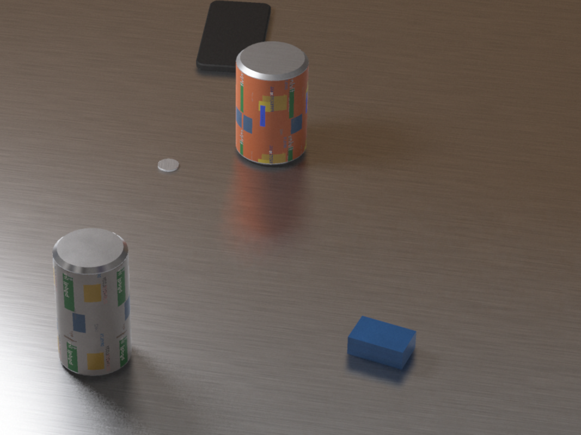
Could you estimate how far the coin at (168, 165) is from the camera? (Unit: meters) 2.06 m
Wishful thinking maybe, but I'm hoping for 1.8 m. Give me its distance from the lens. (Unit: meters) 2.06 m
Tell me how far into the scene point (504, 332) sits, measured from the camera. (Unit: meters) 1.84 m
